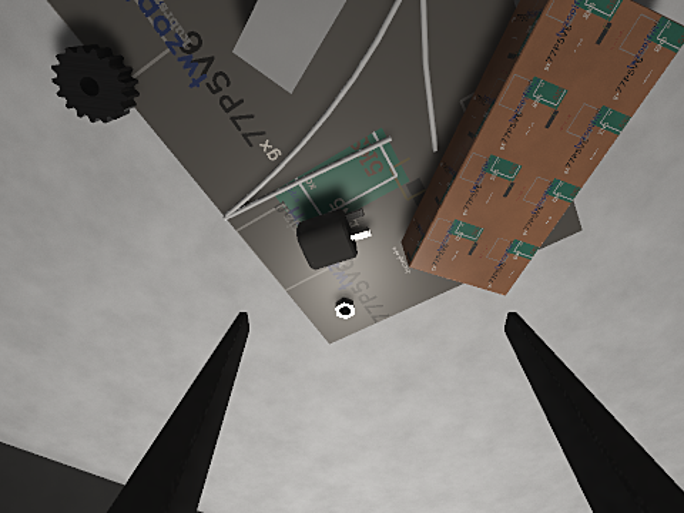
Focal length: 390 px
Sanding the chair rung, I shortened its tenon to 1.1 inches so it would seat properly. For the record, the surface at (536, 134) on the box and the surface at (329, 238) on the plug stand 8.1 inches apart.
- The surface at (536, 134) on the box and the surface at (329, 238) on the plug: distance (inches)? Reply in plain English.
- I'll go with the given 8.1 inches.
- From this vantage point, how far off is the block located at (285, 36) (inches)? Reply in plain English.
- The depth is 11.6 inches.
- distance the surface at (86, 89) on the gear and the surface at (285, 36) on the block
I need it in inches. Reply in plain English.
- Straight line: 7.3 inches.
